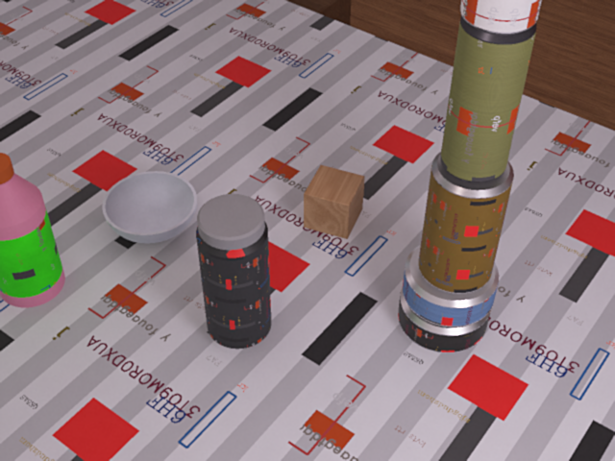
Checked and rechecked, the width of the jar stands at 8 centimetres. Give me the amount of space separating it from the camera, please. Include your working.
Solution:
Real size = 8.0 cm (as stated)
Endpoints: (201, 273), (269, 269)
Size in pixels = sqrt((269 - 201)**2 + (273 - 269)**2) = 68 px
Focal length ~ 870 px
Depth = focal length * real size / size in pixels = 870 * 8.0 / 68 = 102.4 cm
